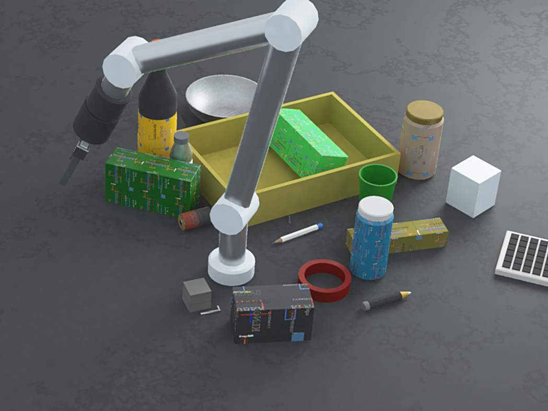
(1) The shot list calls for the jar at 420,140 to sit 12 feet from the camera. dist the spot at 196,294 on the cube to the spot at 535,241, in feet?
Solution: 2.3 feet.
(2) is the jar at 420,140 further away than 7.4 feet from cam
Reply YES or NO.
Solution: YES.
